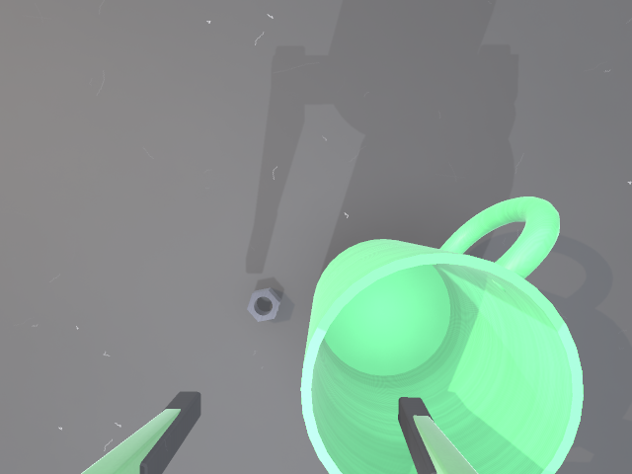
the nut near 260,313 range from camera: 19.6 centimetres
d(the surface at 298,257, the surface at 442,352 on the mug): 9.4 centimetres
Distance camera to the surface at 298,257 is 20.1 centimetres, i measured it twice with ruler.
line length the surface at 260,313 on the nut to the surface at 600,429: 20.4 centimetres
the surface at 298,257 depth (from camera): 20.1 centimetres
